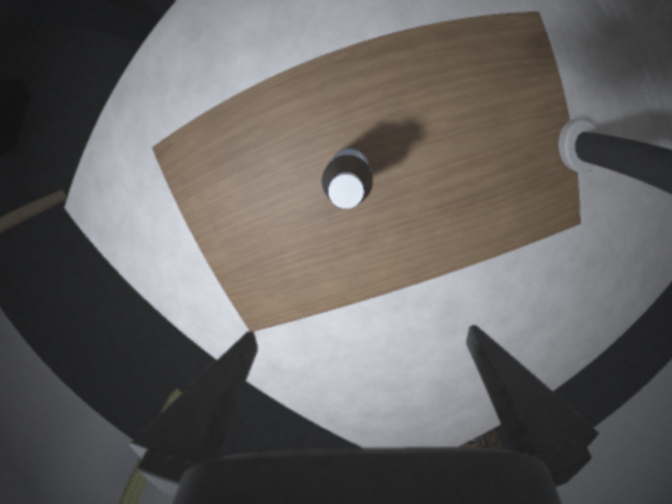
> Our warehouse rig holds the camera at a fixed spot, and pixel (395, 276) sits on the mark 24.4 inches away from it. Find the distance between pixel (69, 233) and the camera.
79.4 inches
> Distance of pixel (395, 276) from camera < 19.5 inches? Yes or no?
No
